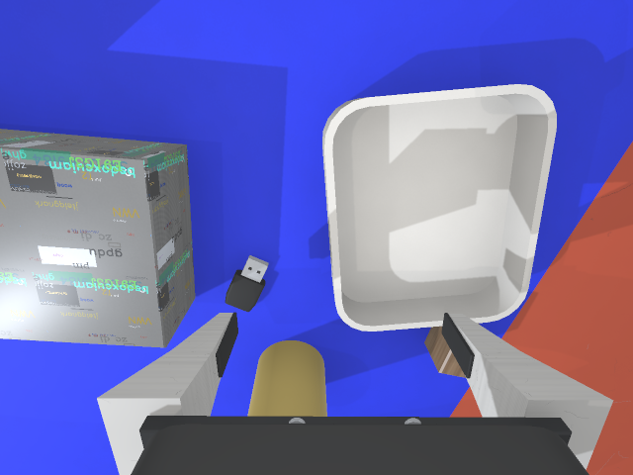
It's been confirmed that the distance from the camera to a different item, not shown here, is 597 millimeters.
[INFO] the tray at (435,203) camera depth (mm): 183
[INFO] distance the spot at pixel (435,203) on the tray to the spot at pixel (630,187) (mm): 109
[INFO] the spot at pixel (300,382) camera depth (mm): 188
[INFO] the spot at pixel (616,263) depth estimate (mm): 203
